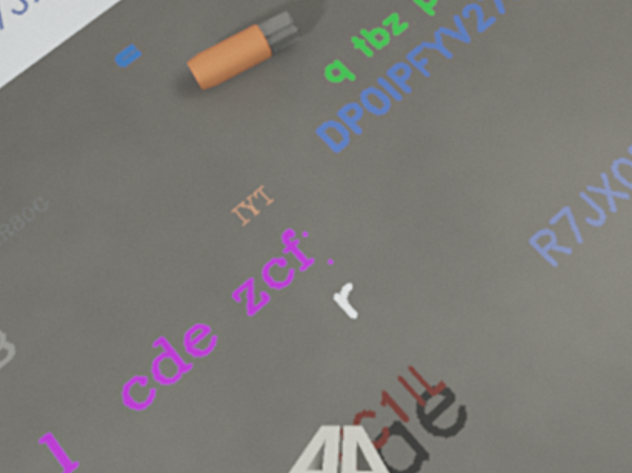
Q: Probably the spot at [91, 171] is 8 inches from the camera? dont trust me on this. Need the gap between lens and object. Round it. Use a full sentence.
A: The camera sees the spot at [91, 171] at a depth of 11 inches.
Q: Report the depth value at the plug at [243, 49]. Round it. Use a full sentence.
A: The camera sees the plug at [243, 49] at a depth of 11 inches.
